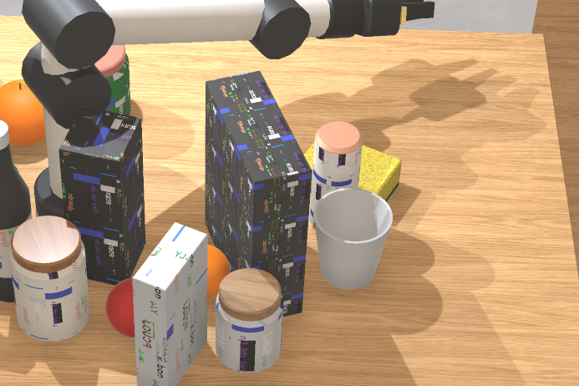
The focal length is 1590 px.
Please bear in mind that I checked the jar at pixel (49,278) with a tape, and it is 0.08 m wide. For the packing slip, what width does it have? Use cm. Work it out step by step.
True size = 8.0 cm (from the question)
There's nothing to calculate: the width is 8.0 cm.
